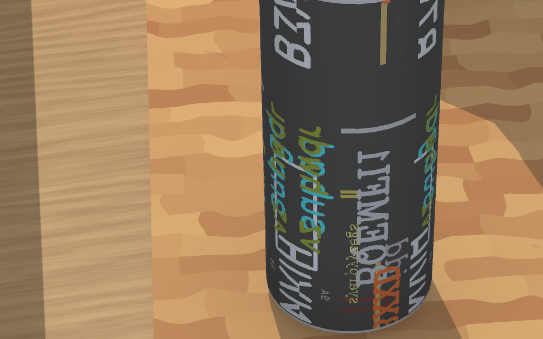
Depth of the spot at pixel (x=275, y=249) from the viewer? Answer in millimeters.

631 mm

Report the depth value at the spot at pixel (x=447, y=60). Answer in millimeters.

750 mm

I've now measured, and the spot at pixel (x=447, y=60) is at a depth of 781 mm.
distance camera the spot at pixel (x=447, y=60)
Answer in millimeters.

781 mm

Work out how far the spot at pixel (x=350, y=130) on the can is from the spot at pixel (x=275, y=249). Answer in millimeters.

66 mm

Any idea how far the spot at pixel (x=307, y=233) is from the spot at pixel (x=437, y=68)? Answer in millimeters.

68 mm

